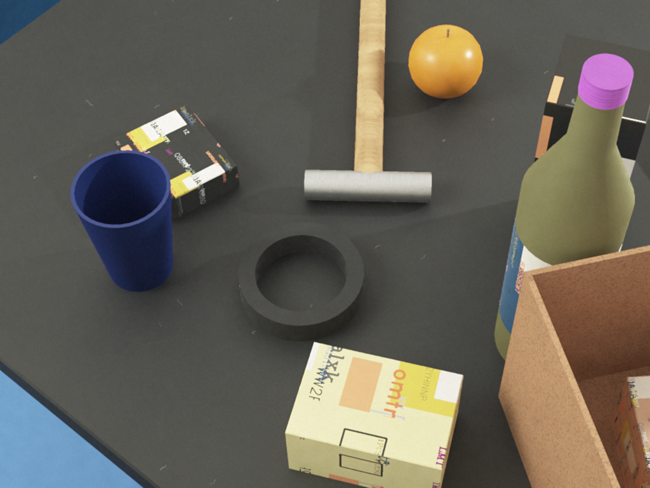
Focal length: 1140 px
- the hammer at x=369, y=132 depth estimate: 1024 millimetres
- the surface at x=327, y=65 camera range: 1110 millimetres
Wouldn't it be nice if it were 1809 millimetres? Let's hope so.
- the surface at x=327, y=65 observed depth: 1110 millimetres
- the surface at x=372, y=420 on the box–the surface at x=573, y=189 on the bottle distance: 219 millimetres
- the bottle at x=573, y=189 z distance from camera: 735 millimetres
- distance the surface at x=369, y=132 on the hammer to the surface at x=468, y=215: 116 millimetres
